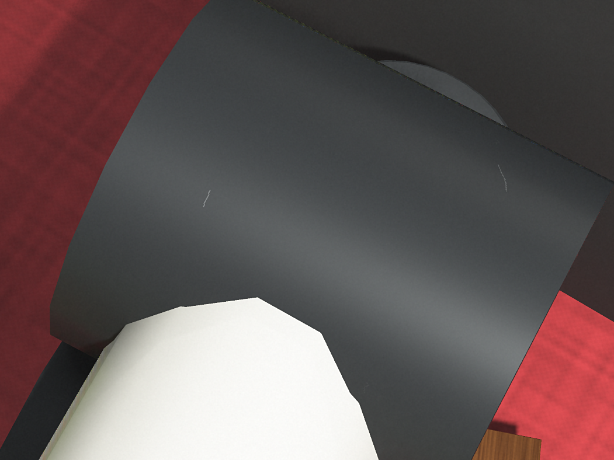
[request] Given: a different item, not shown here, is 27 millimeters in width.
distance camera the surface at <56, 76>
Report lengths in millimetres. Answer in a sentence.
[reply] Relative to the camera, the surface at <56, 76> sits at a depth of 1039 millimeters.
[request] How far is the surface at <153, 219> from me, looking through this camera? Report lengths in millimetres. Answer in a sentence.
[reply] The depth of the surface at <153, 219> is 637 millimeters.
